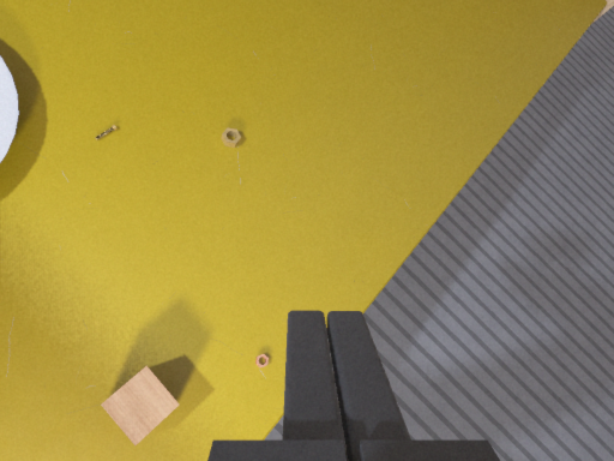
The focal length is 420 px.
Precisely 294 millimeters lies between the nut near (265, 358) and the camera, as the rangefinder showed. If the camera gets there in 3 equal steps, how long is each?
98 millimeters.
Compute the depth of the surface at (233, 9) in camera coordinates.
Around 395 millimeters.
